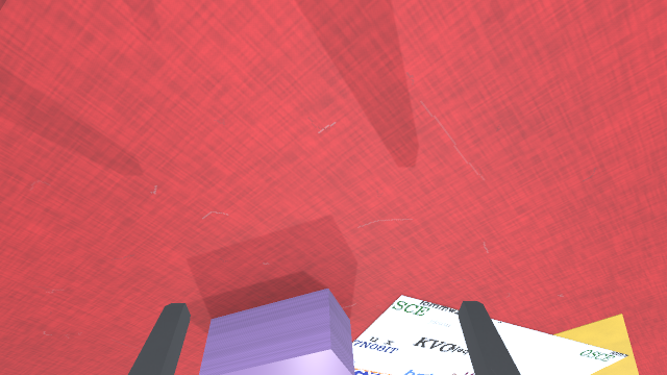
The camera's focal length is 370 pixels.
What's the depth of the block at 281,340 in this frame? 20.1 cm.
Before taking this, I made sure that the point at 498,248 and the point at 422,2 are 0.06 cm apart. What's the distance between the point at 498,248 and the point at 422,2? It looks closer to 13.5 cm, so I'd double-check that 0.06 cm.
